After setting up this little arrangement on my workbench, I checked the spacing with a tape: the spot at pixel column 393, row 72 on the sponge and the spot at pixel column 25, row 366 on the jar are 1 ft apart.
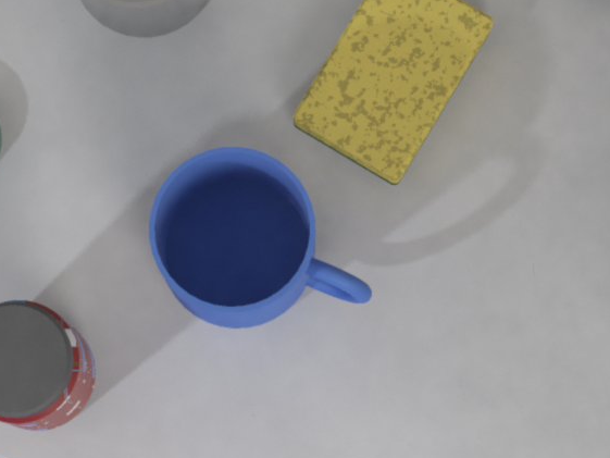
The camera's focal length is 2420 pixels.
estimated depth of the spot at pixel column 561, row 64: 5 ft
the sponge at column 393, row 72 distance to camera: 5 ft
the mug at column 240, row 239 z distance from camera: 5 ft
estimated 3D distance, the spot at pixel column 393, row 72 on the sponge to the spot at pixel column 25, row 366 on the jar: 1 ft
